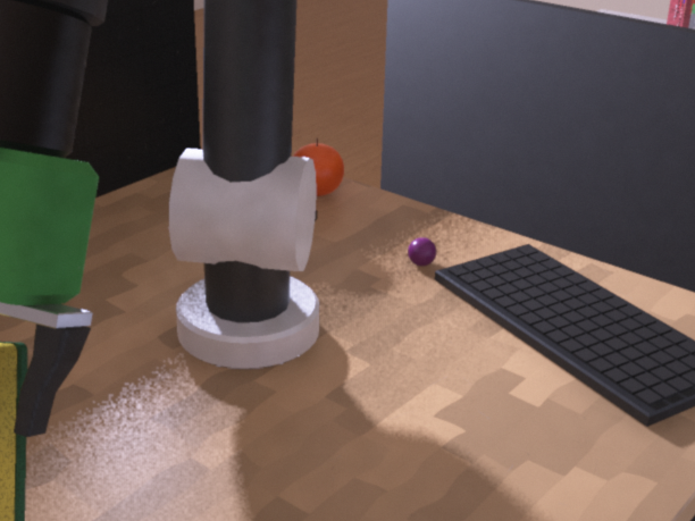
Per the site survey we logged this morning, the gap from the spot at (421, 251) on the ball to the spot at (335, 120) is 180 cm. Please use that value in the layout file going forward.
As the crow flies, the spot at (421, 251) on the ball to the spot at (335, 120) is 180 cm.
